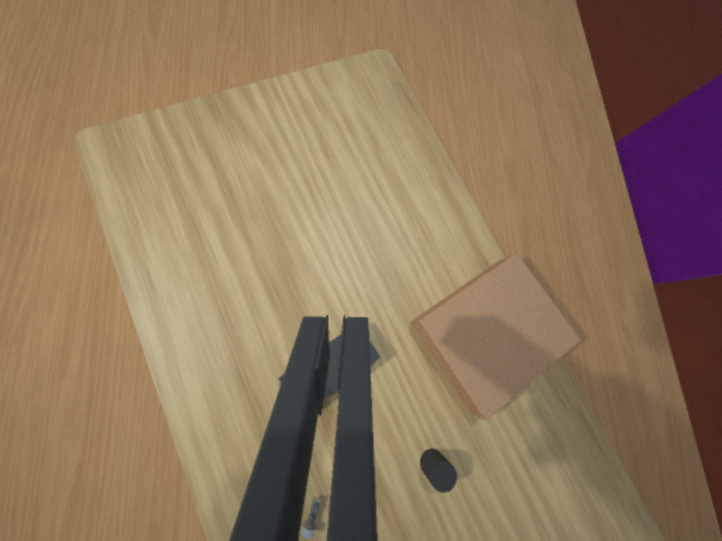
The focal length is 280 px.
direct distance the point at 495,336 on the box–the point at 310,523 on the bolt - 20.5cm
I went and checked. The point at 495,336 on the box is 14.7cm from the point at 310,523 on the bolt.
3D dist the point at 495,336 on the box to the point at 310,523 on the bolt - 14.7cm
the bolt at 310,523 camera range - 15.2cm
